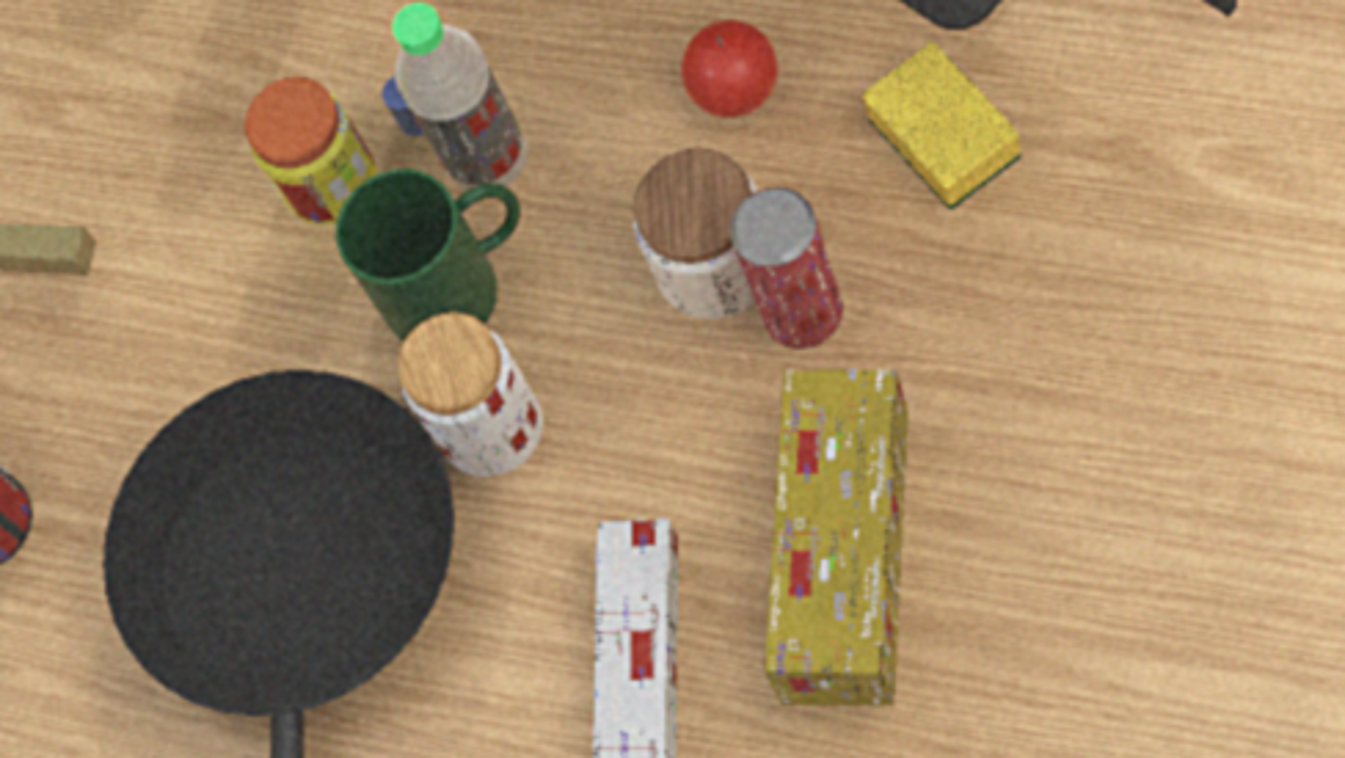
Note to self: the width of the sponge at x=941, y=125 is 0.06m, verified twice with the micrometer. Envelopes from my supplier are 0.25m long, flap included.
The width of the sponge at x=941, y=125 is 0.06m.
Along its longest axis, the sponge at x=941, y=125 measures 0.09m.
